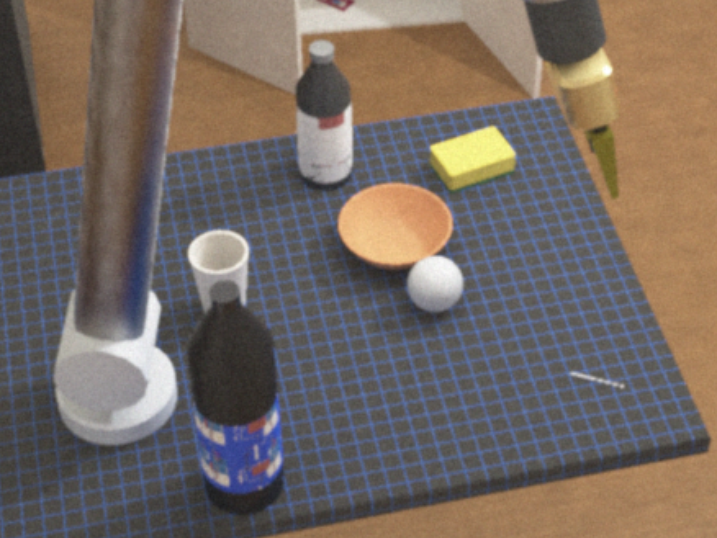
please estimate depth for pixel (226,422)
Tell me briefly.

About 5.6 ft from the camera.

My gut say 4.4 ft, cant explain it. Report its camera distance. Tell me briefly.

Approximately 5.6 ft.

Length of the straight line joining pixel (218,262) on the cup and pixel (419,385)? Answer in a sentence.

They're about 0.9 ft apart.

